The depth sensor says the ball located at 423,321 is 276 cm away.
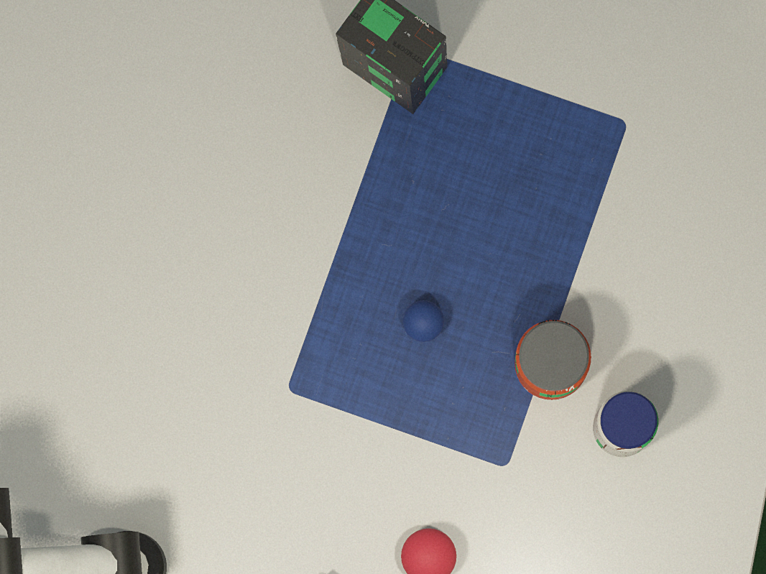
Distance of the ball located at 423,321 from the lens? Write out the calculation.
Distance = 276.0 cm (as stated)
So the depth is 276.0 cm.
